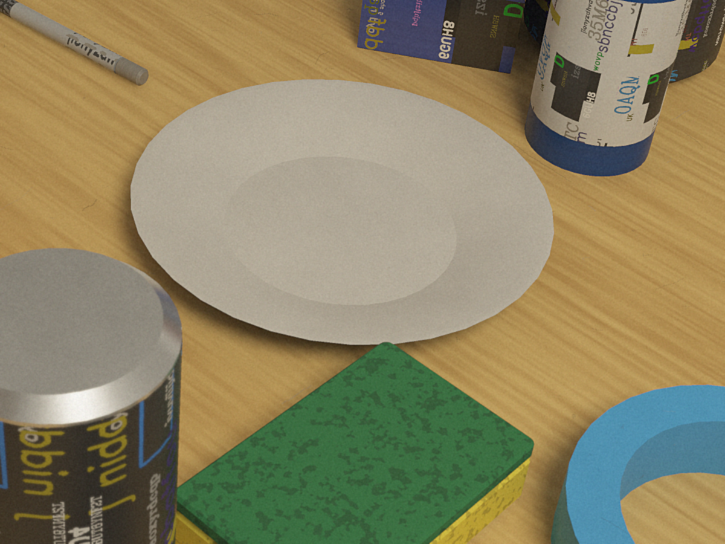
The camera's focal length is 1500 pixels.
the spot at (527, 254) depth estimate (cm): 53.3
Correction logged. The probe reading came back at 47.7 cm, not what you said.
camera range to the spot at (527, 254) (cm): 47.7
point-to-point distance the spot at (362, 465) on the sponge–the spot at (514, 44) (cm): 23.5
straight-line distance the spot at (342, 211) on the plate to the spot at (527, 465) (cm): 12.9
